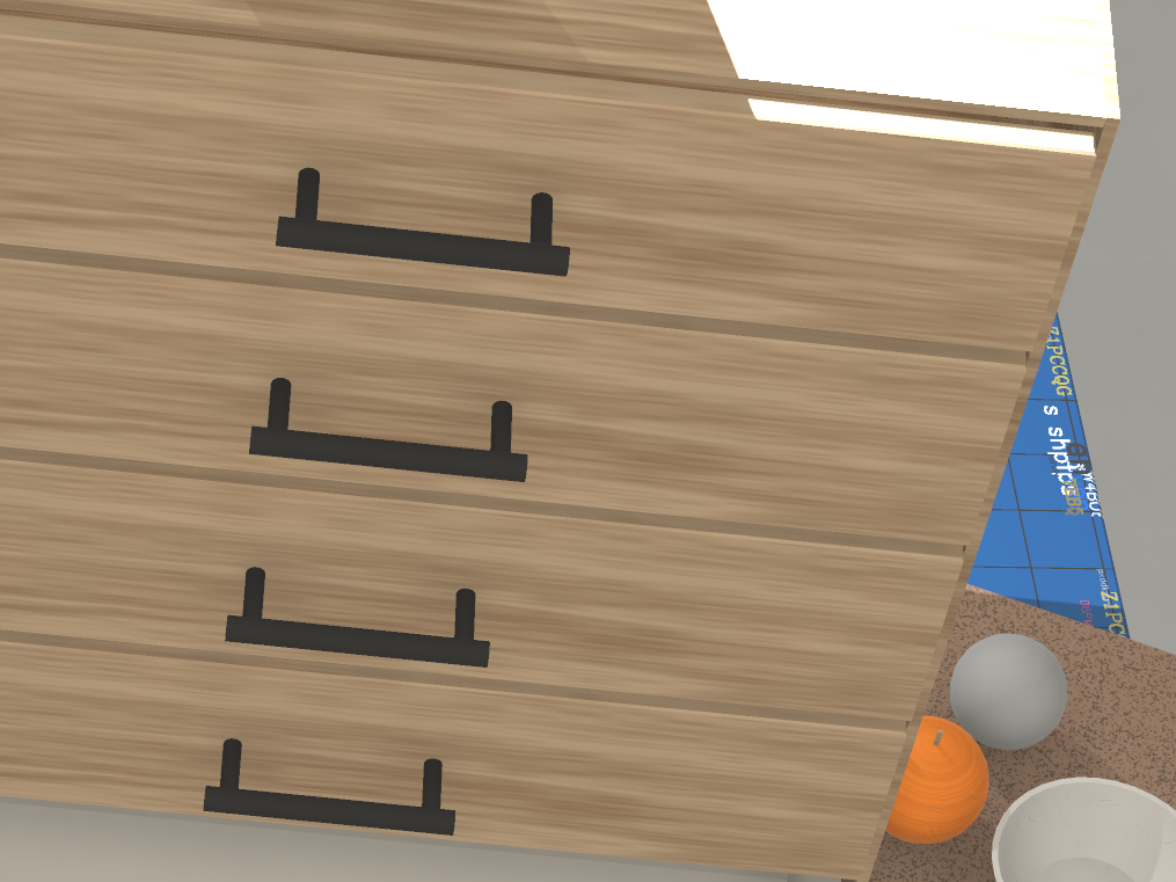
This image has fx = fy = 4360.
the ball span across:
0.06 m
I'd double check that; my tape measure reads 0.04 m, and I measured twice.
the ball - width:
0.04 m
